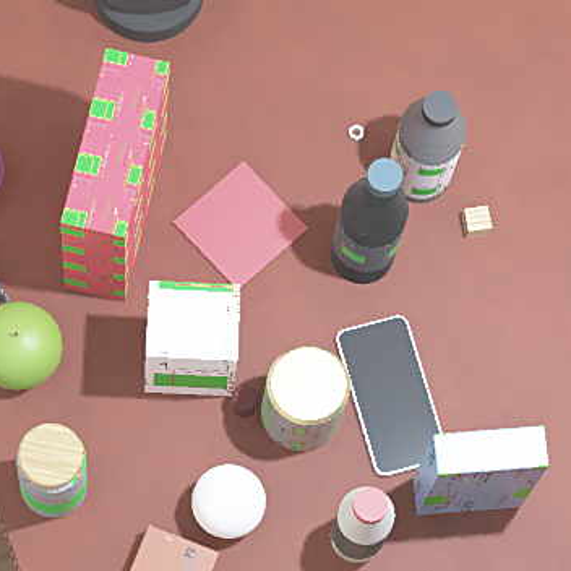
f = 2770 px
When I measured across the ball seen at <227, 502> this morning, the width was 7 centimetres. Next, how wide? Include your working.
True span = 7.0 cm (from the question)
No estimate is needed, so the answer is 7.0 cm.
